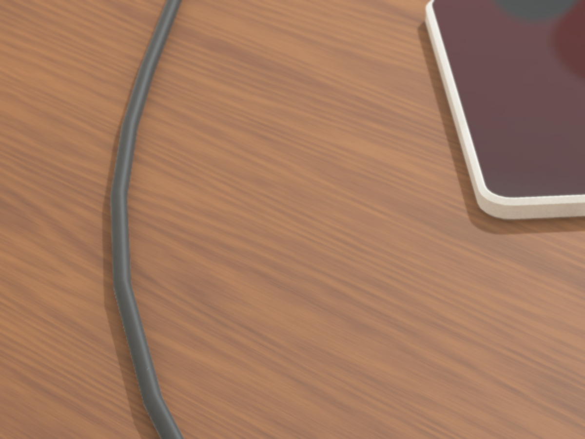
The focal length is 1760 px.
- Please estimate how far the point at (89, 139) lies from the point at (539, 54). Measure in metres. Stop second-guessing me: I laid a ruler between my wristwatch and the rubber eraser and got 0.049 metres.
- 0.162 m.
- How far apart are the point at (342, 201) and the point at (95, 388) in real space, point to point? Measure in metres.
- 0.116 m.
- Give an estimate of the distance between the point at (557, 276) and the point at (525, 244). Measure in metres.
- 0.019 m.
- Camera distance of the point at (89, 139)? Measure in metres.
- 0.593 m.
